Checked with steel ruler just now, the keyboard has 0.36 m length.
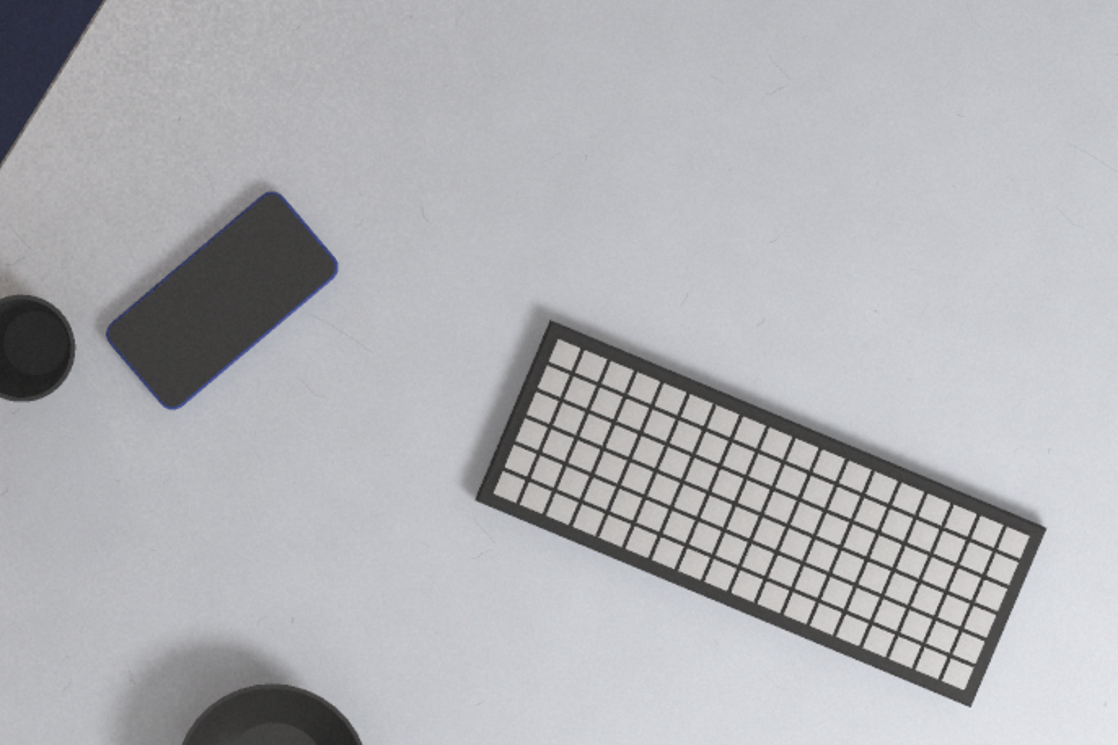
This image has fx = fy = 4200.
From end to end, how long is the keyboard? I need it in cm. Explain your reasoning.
Physical size: about 36.0 cm (as stated)
No estimate is needed, so the answer is 36.0 cm.
